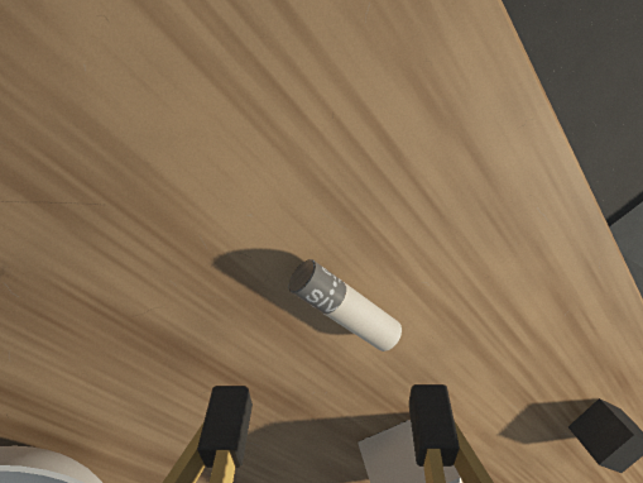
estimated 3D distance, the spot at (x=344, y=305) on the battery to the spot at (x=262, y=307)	3.3 cm
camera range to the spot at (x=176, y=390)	18.1 cm
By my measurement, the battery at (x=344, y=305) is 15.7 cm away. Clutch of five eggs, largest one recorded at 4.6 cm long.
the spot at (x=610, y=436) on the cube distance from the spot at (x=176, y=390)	23 cm
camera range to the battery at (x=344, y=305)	15.7 cm
